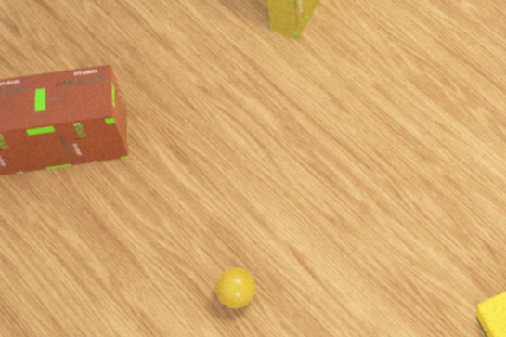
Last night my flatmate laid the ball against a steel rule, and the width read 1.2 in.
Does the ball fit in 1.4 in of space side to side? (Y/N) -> Y
